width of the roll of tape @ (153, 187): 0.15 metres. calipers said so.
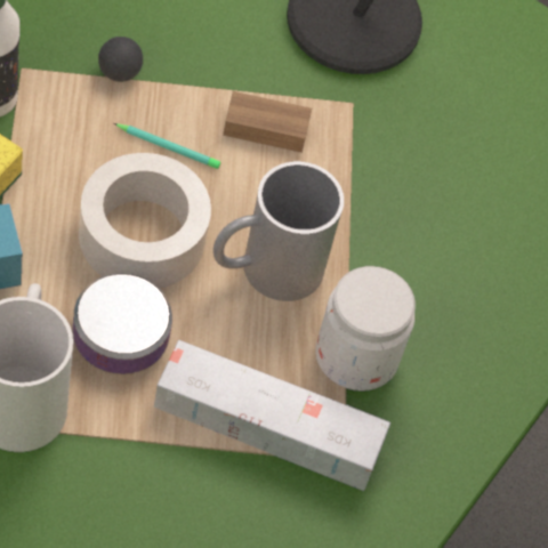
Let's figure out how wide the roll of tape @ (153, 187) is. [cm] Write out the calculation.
True size = 15.0 cm (given)
No estimate is needed, so the answer is 15.0 cm.
